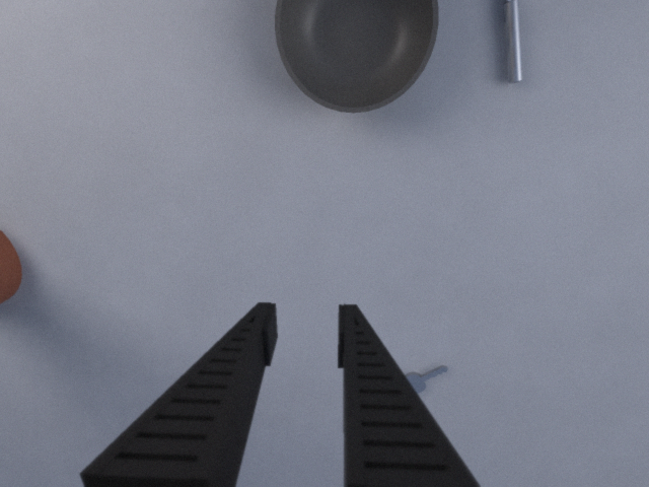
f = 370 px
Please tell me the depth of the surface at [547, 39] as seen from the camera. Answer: 22.7 centimeters from the camera.
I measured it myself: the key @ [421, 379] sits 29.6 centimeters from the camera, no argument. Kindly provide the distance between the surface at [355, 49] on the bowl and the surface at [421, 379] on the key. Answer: It comes to 24.2 centimeters.
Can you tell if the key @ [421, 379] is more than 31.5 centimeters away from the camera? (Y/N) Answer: N
